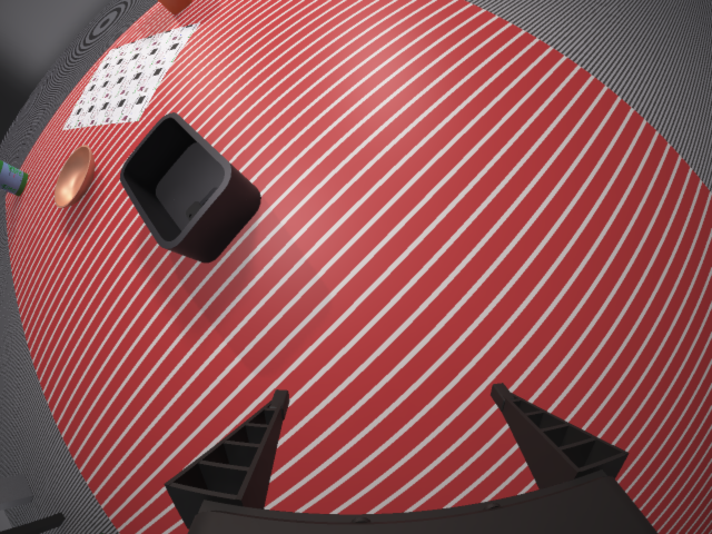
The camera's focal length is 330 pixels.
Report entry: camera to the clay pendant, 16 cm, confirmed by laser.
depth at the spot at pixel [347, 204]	28.4 cm
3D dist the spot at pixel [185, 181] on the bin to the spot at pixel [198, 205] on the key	4.3 cm
